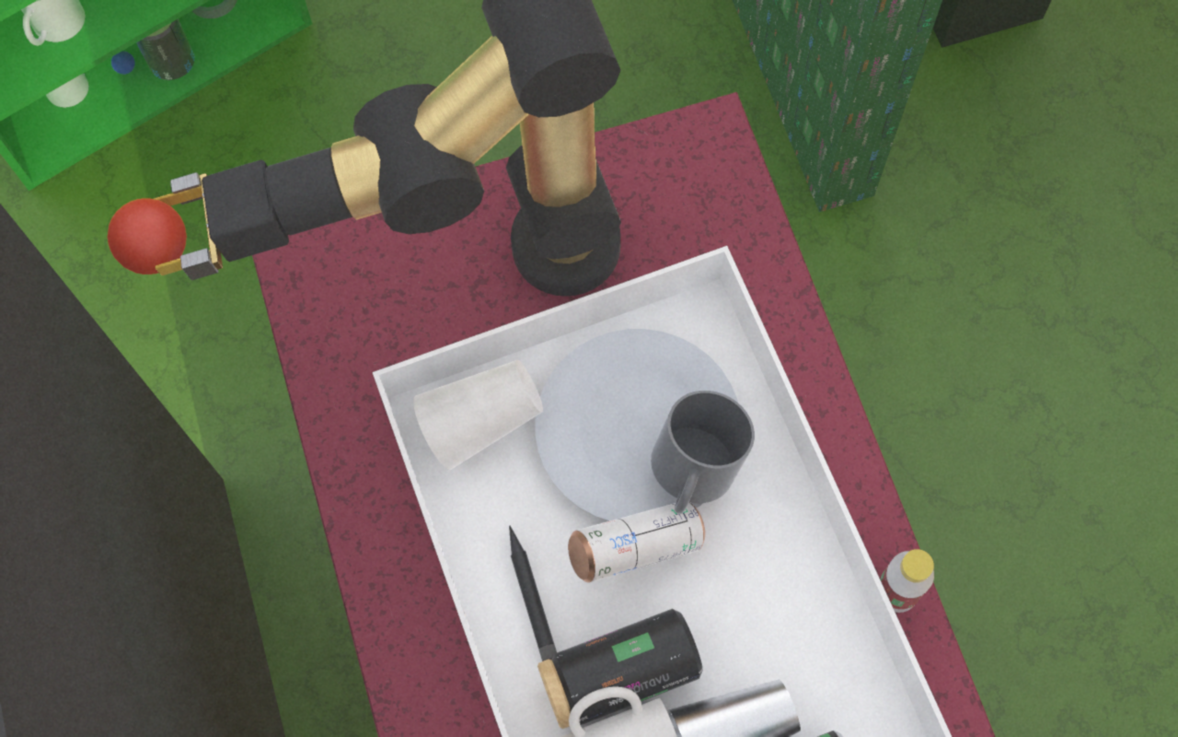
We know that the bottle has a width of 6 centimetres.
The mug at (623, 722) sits 205 centimetres from the camera.
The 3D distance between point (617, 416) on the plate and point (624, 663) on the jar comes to 39 centimetres.
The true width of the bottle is 6 centimetres.
